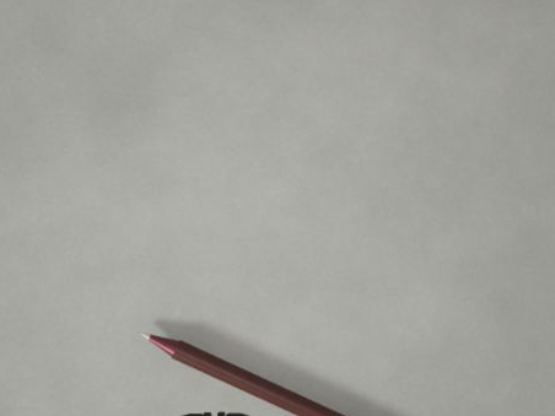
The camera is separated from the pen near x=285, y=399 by 20.9 cm.
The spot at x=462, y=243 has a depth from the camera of 23.1 cm.
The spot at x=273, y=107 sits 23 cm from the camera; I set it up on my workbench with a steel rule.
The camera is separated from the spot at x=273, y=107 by 23 cm.
